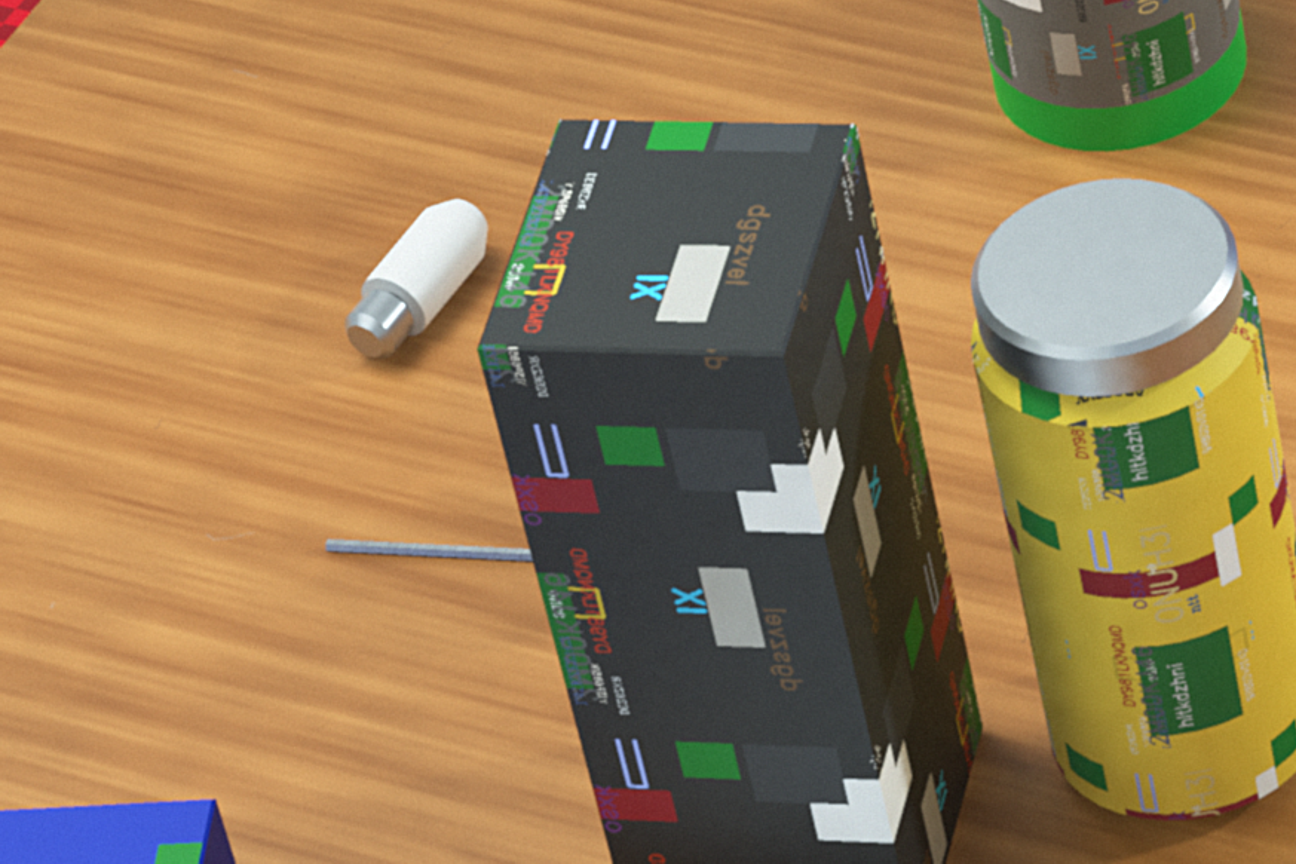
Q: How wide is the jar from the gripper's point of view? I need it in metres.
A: About 0.06m across.
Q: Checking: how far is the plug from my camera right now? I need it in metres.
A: The plug sits about 1.88m away.
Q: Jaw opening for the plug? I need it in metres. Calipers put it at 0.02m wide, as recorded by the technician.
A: 0.02m wide.
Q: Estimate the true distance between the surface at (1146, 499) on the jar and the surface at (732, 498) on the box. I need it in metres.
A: 0.1m
